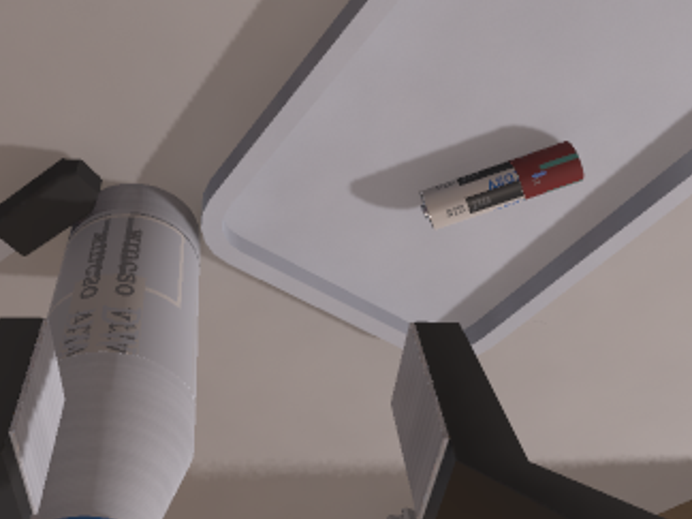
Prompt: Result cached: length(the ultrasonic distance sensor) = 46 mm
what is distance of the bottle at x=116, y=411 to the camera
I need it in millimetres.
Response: about 163 mm

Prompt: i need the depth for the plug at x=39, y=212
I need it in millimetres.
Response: about 216 mm

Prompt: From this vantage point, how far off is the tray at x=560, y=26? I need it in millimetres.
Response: about 217 mm

